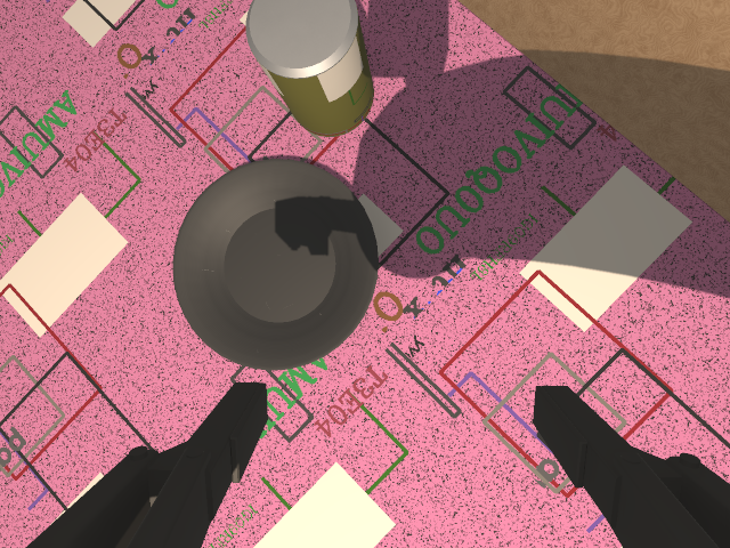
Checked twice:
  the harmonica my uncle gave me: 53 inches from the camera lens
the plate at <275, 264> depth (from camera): 15.3 inches
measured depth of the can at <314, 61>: 11.2 inches
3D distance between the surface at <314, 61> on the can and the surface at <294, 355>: 8.5 inches
